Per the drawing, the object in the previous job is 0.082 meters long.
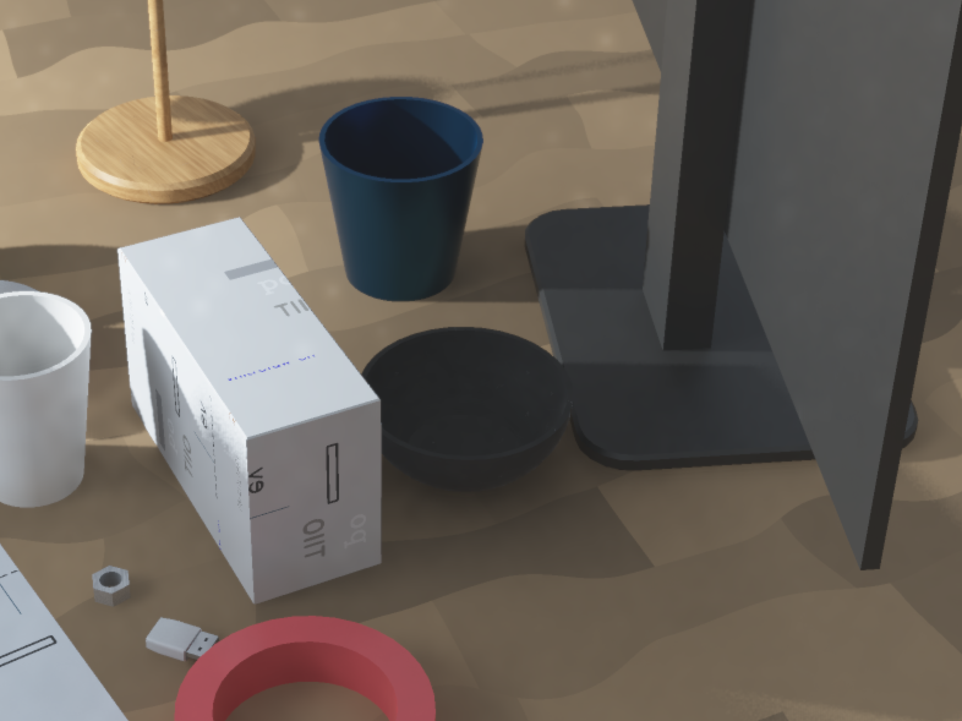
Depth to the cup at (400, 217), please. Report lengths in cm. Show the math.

Physical size ~ 11.0 cm
Edge pixels: (368, 295), (410, 96)
Size in pixels = sqrt((410 - 368)**2 + (295 - 96)**2) = 203 px
Focal length ~ 2130 px
Distance from the camera = focal length * physical size / size in pixels = 2130 * 11.0 / 203 = 115.4 cm
